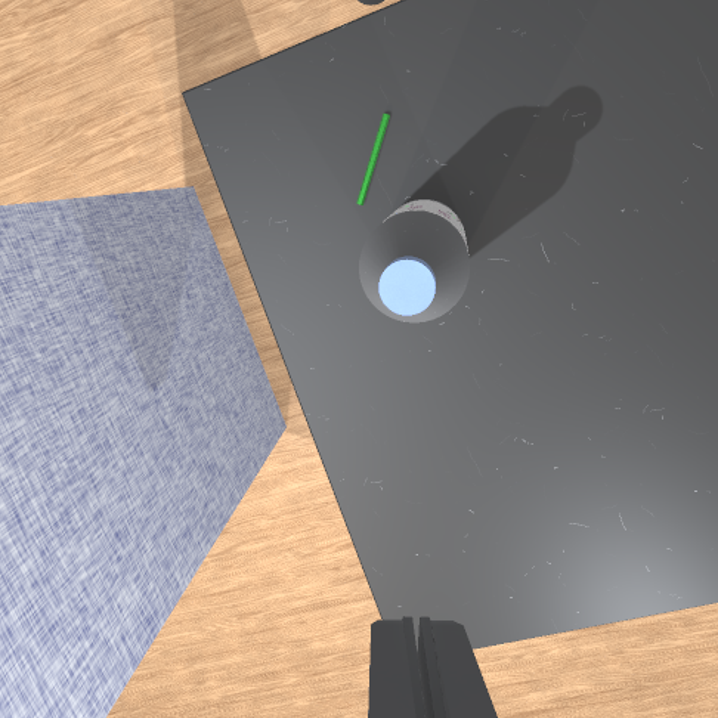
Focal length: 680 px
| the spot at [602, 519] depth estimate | 24.2 inches. |
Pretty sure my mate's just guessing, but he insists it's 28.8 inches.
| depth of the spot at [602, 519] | 24.2 inches. |
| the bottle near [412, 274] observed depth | 14.1 inches. |
